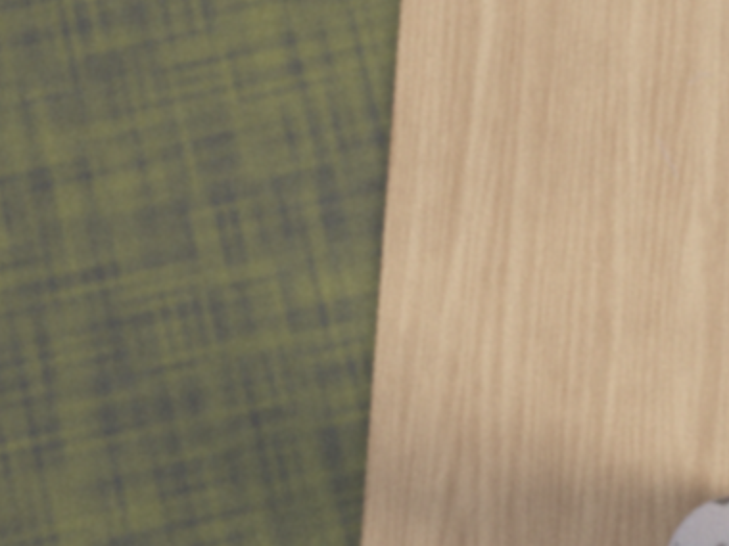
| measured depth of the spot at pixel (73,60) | 17.1 inches. |
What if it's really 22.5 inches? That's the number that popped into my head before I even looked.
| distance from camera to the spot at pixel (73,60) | 17.1 inches. |
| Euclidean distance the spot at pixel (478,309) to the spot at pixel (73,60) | 6.6 inches. |
